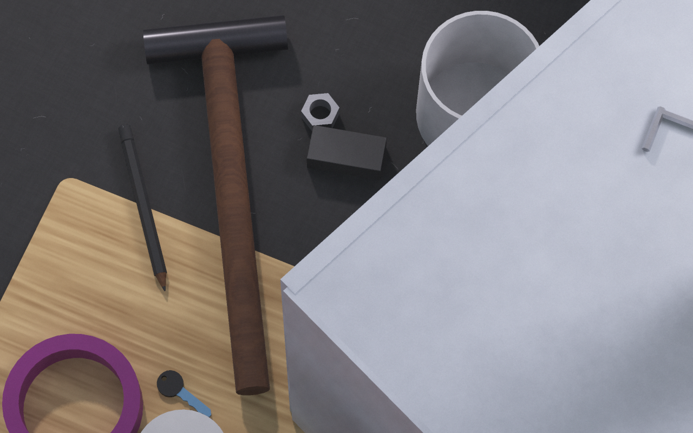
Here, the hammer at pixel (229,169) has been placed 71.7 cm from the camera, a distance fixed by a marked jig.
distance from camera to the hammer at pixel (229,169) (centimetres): 71.7
